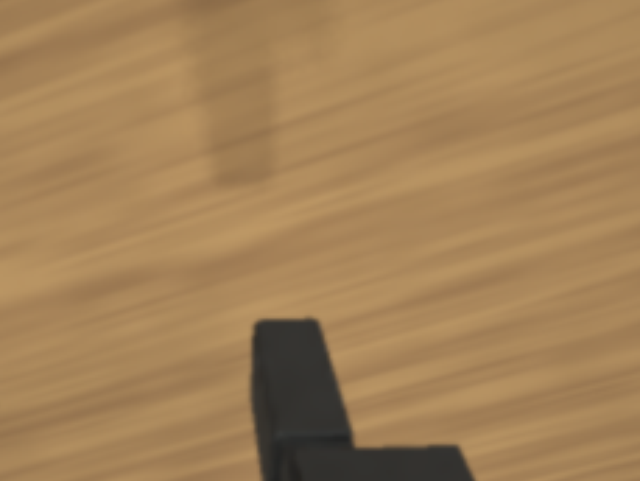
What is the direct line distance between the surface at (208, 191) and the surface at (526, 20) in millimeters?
55
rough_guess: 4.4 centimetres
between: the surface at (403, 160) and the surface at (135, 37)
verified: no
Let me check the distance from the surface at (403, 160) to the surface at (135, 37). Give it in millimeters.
48
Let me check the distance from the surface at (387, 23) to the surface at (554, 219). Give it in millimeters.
48
